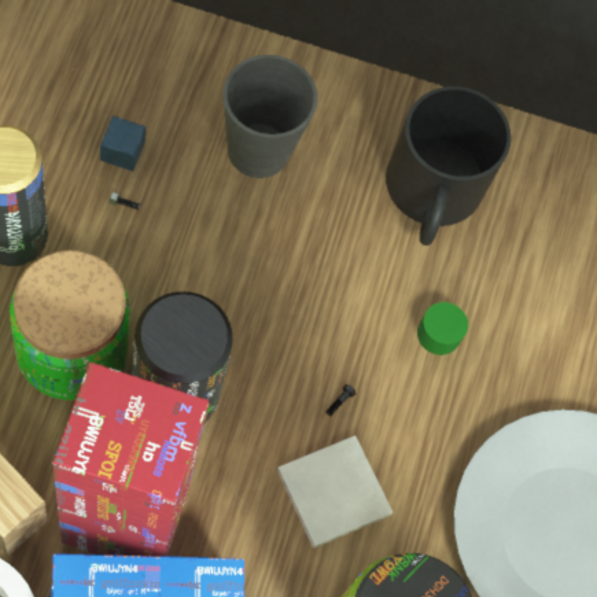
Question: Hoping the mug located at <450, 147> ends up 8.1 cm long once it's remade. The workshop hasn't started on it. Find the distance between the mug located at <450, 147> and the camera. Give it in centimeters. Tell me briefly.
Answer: Depth: 116.1 cm.

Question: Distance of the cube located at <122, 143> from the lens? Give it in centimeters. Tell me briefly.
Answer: 112.4 cm from the camera.

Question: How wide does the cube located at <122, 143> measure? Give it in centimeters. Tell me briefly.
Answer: The cube located at <122, 143>: about 3.1 cm.

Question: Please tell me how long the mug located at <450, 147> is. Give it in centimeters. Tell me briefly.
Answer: close to 10.8 cm

